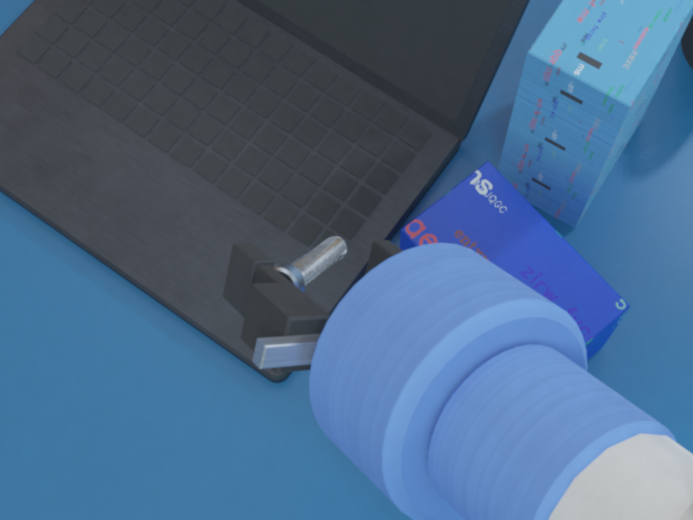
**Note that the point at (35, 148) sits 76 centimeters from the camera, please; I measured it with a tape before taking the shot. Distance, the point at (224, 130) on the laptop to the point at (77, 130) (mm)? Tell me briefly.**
It comes to 100mm.

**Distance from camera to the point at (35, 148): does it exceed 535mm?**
yes

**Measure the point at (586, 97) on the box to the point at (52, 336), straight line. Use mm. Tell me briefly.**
It comes to 367mm.

